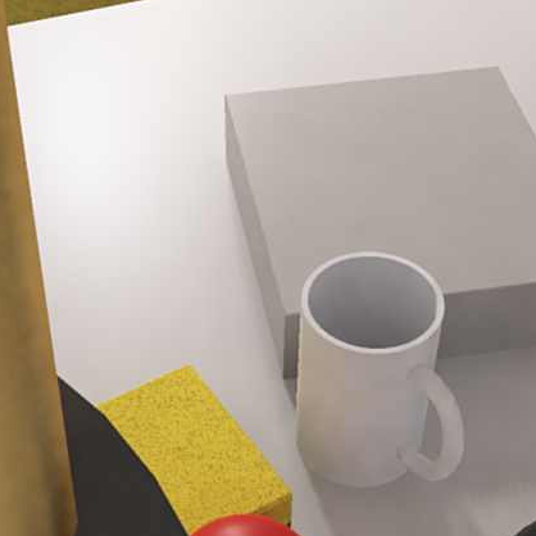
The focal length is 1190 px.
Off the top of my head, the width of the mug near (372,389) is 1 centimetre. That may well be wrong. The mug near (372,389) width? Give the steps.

Distance from the camera ≈ 57.4 cm
Endpoints: (299, 369), (432, 369)
Span in the image = 432 − 299 = 133 px
Actual span = distance from the camera × span in the image / focal length = 57.4 × 133 / 1190 = 6.4 cm
